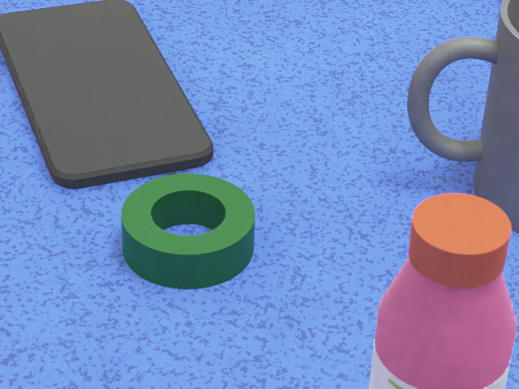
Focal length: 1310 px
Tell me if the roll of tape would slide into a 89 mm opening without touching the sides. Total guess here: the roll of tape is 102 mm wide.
Yes
